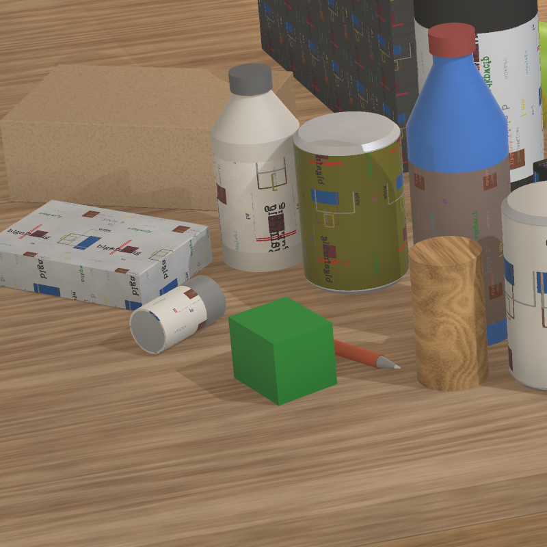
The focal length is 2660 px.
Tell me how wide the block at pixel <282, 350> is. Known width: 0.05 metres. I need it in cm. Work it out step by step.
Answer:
Physical span ≈ 5.0 cm (your figure)
No estimate is needed, so the answer is 5.0 cm.
